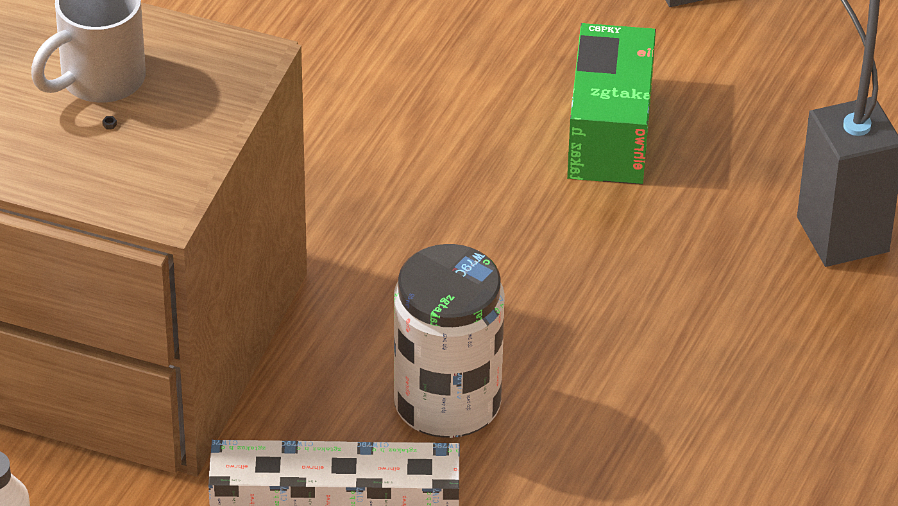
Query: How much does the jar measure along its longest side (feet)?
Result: I make the jar about 0.5 ft.
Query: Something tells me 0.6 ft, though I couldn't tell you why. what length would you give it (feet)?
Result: Probably 0.5 ft.
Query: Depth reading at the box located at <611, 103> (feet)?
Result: Depth: 9.8 ft.
